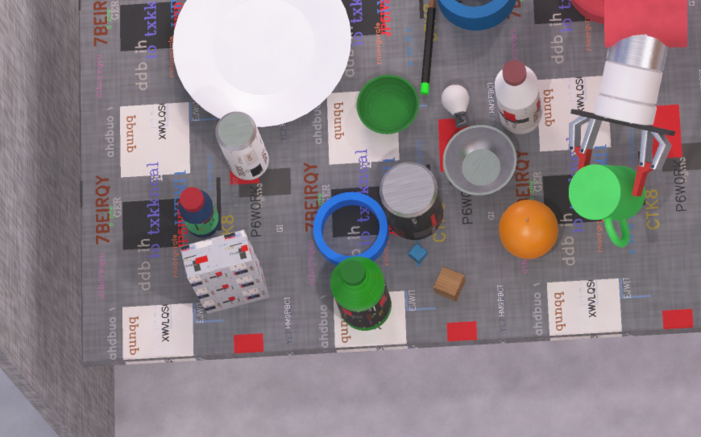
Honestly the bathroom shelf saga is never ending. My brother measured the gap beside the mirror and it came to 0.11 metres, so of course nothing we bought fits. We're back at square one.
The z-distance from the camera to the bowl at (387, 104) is 4.14 metres.
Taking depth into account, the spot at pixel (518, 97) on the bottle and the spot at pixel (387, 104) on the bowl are 0.22 metres apart.
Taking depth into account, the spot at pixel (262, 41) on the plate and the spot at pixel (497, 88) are 0.36 metres apart.
